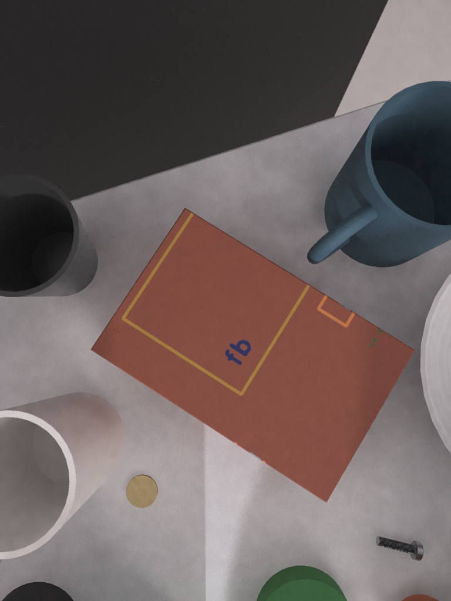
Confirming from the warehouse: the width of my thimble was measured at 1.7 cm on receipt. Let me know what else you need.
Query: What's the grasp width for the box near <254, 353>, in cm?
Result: 9.9 cm
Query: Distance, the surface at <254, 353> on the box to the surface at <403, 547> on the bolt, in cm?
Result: 17.1 cm
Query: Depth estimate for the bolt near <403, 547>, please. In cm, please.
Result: 30.4 cm
